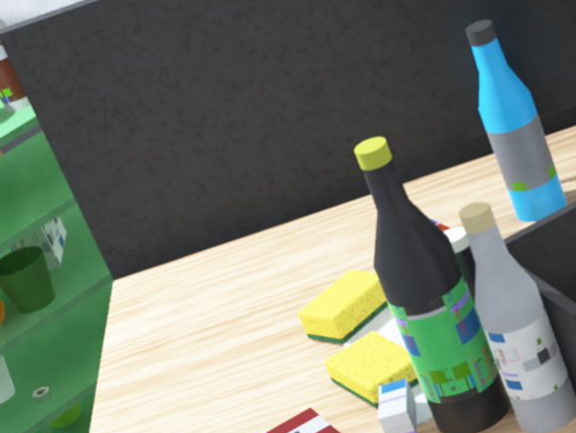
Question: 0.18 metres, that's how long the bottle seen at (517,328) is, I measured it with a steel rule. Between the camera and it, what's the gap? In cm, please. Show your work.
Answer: Actual span = 18.0 cm (given)
Opposite edges: (471, 202), (555, 430)
Apparent span = sqrt((555 - 471)**2 + (430 - 202)**2) = 243 px
Focal length ~ 2080 px
Depth = focal length * actual span / apparent span = 2080 * 18.0 / 243 = 154.1 cm
